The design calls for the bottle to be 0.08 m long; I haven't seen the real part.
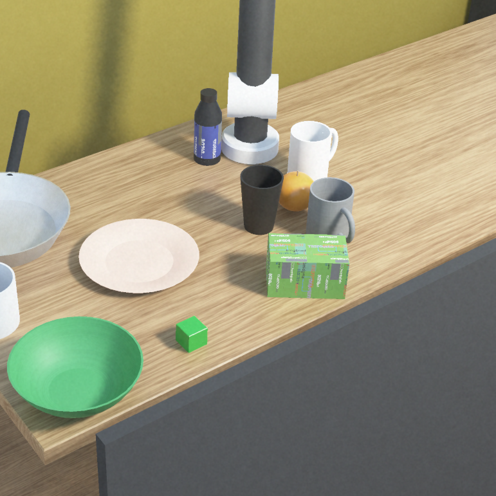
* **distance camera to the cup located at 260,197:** 1.7 m
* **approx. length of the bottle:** 0.15 m
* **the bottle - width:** 0.05 m
